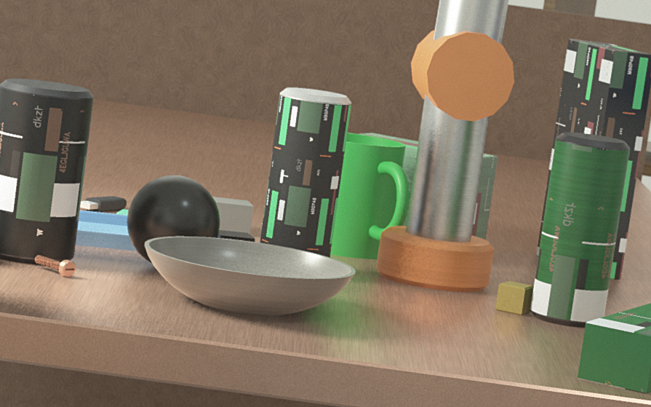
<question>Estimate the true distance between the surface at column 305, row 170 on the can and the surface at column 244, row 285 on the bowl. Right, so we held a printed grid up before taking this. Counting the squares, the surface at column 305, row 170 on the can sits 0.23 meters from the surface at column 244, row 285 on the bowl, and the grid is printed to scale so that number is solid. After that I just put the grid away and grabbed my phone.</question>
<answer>0.23 meters.</answer>
